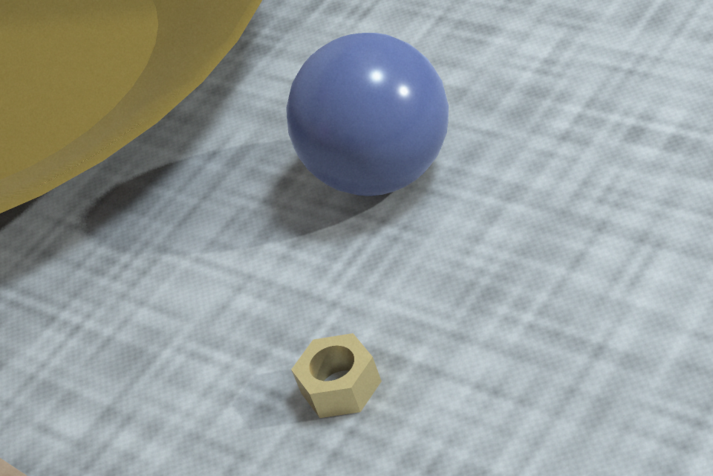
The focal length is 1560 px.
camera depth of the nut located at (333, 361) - 13.7 inches
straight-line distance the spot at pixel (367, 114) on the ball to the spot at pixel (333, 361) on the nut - 2.3 inches
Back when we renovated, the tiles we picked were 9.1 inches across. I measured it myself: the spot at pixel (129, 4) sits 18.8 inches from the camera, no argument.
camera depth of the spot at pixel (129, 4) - 18.8 inches
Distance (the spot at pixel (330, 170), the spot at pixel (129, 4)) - 5.3 inches
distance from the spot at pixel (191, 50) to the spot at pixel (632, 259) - 5.8 inches
